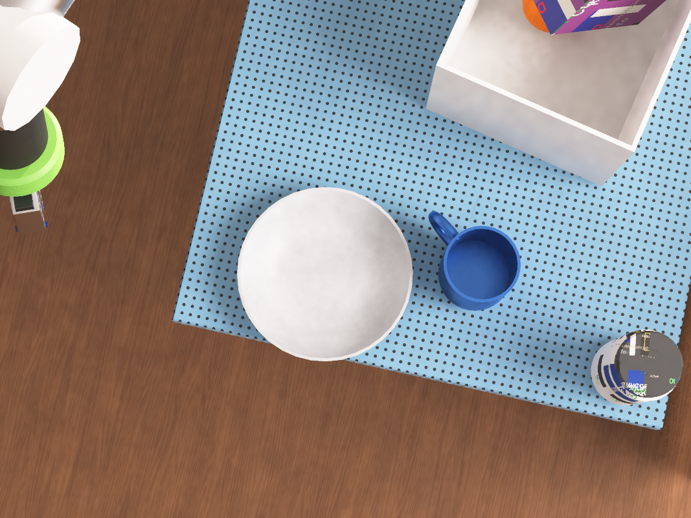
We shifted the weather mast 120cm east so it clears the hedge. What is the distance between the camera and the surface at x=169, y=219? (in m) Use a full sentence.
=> Along the camera's viewing axis, the surface at x=169, y=219 is 2.33m out.
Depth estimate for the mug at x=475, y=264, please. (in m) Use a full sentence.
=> The mug at x=475, y=264 has a depth from the camera of 1.5m.
